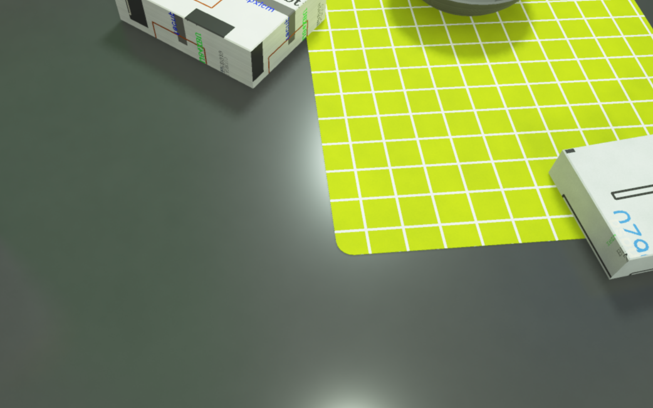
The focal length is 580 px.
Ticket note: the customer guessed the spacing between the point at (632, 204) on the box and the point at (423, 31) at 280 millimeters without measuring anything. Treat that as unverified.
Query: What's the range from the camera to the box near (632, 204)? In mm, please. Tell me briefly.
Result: The scene depth at the box near (632, 204) is 370 millimeters.
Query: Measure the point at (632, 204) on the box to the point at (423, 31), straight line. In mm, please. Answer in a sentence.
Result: The distance from the point at (632, 204) on the box to the point at (423, 31) is 220 millimeters.
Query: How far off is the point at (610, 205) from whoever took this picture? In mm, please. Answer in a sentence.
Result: The camera sees the point at (610, 205) at a depth of 369 millimeters.
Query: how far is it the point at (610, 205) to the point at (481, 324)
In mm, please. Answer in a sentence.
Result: Measured point to point, the point at (610, 205) and the point at (481, 324) are 112 millimeters apart.
